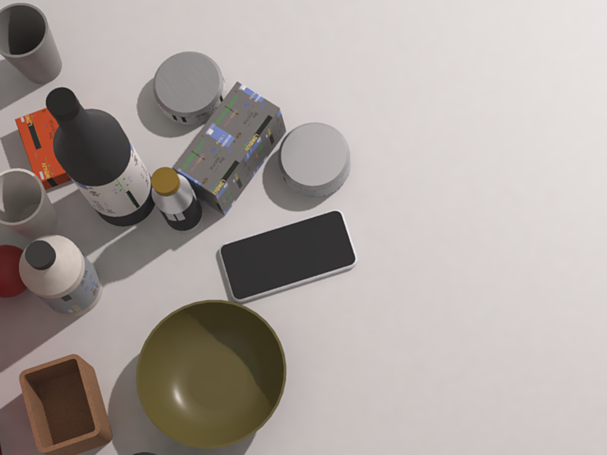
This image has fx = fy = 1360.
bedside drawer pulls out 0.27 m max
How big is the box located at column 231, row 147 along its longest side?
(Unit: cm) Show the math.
Distance from the camera ≈ 157.7 cm
Opposite edges: (196, 195), (265, 99)
Apparent size = sqrt((265 - 196)^2 + (195 - 99)^2) = 118 px
Actual size = distance from the camera * apparent size / focal length = 157.7 * 118 / 1360 = 13.7 cm
